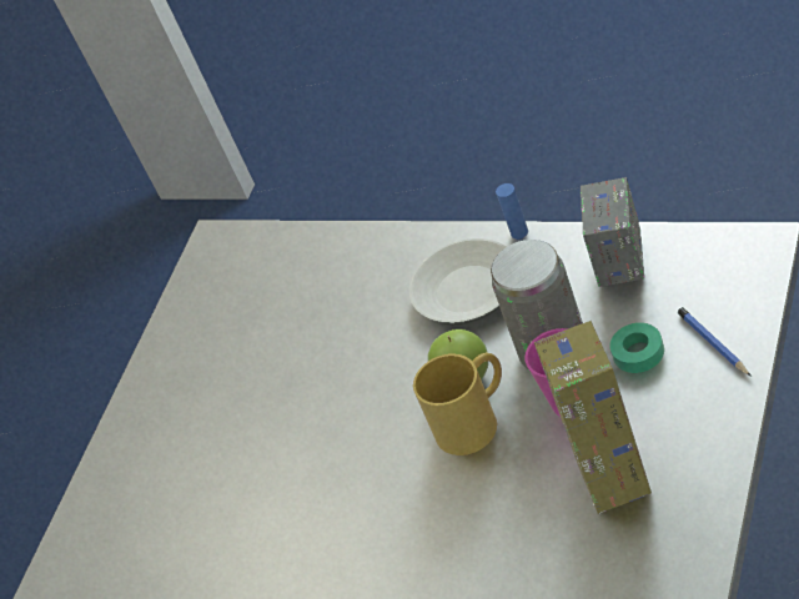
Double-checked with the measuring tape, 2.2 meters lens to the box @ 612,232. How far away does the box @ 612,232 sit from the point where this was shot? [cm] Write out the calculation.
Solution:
Depth ≈ 220.0 cm (from the question)
So the depth is 220.0 cm.
